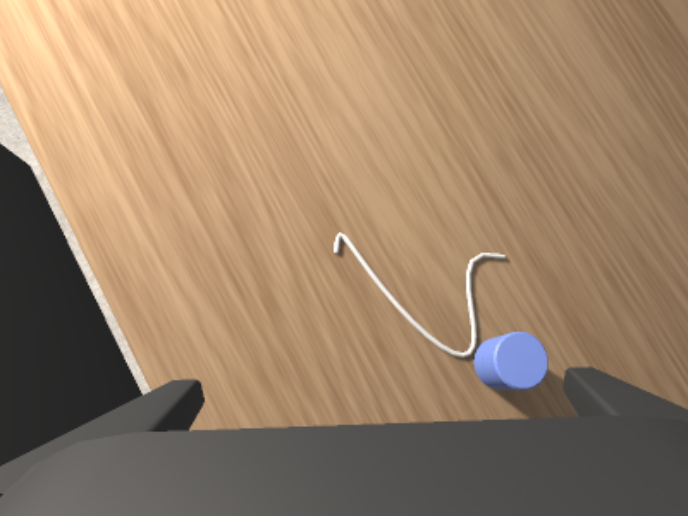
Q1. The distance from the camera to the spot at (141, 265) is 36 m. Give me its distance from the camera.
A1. I think there's been a mix-up: it looks like 35.5 centimetres, not 36 m.

